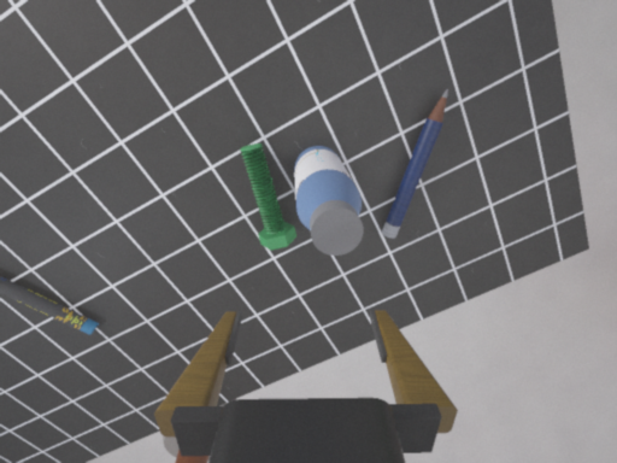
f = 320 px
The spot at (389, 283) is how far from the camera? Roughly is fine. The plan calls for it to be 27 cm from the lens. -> 37 cm
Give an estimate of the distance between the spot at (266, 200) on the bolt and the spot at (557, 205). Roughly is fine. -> 30 cm
